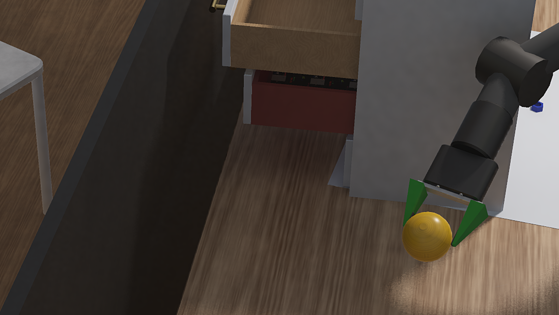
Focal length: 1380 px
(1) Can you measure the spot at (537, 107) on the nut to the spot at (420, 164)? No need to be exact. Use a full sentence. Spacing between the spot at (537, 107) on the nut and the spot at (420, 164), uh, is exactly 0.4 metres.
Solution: Measured point to point, the spot at (537, 107) on the nut and the spot at (420, 164) are 0.4 metres apart.
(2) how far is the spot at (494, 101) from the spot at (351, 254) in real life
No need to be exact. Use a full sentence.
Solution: The Euclidean distance from the spot at (351, 254) to the spot at (494, 101) measures 0.4 metres.
